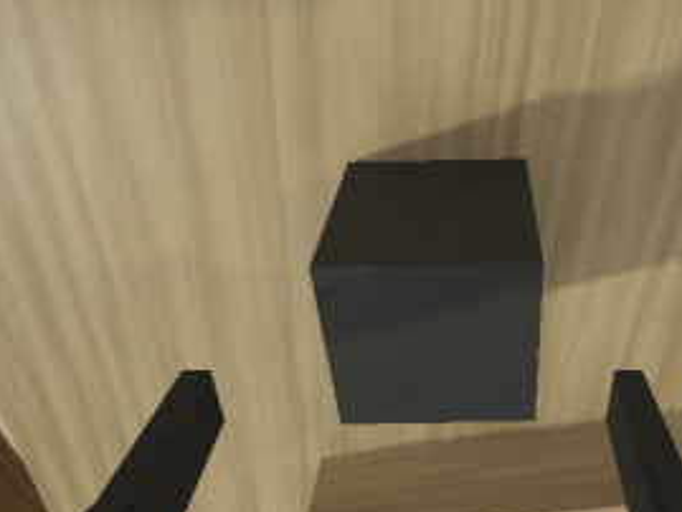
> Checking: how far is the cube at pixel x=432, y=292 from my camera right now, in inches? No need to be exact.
5 inches
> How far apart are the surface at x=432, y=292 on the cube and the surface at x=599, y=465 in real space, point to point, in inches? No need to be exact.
5 inches
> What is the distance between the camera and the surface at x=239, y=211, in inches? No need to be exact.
7 inches
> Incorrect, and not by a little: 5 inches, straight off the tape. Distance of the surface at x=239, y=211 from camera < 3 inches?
No
